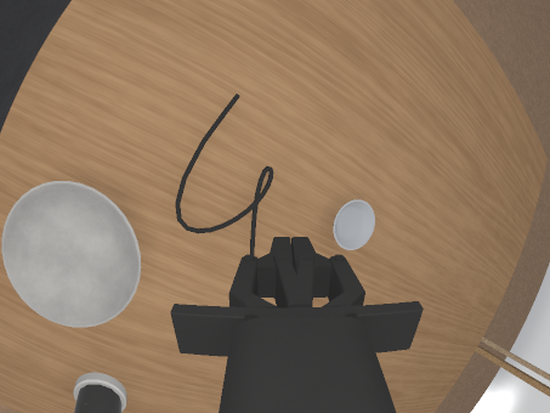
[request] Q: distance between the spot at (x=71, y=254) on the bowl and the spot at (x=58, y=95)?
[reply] 0.206 m
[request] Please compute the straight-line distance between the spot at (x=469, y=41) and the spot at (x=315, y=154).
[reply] 0.508 m
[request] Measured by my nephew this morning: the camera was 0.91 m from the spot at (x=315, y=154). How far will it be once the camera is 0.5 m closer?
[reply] 0.41 m
